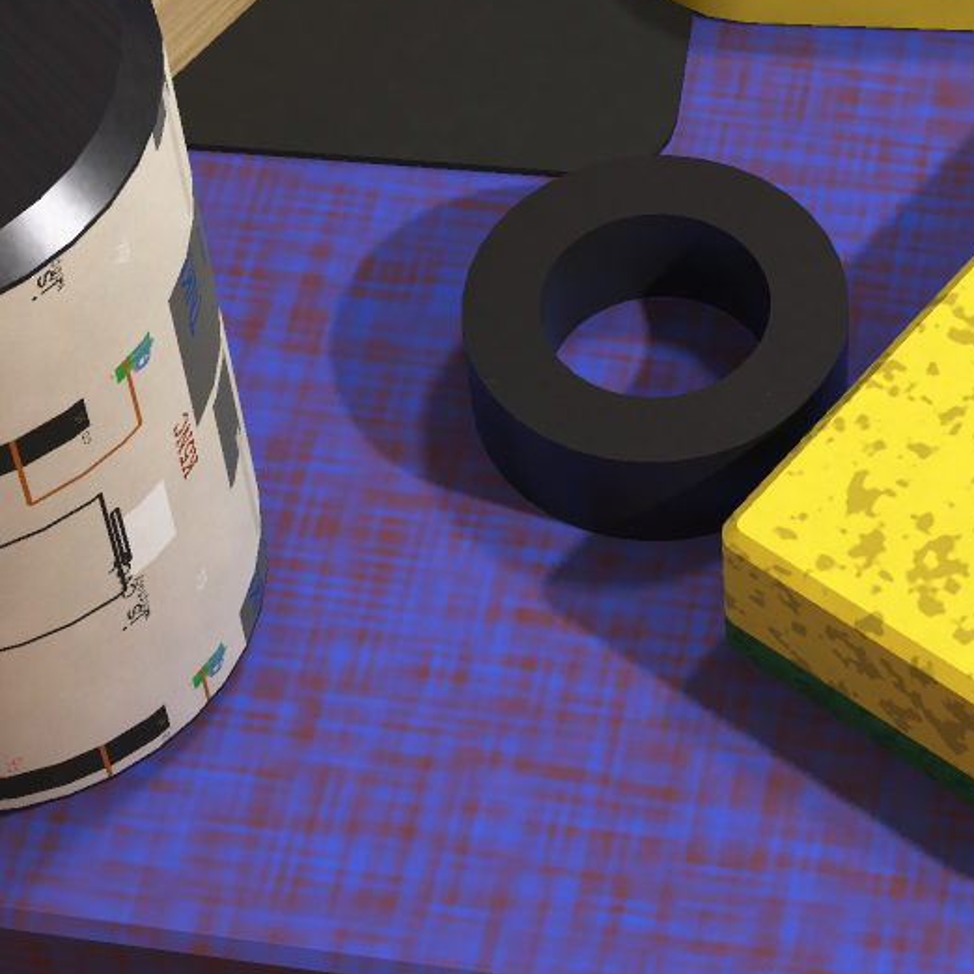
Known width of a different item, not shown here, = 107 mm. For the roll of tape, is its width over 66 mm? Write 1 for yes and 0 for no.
0

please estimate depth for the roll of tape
~545 mm

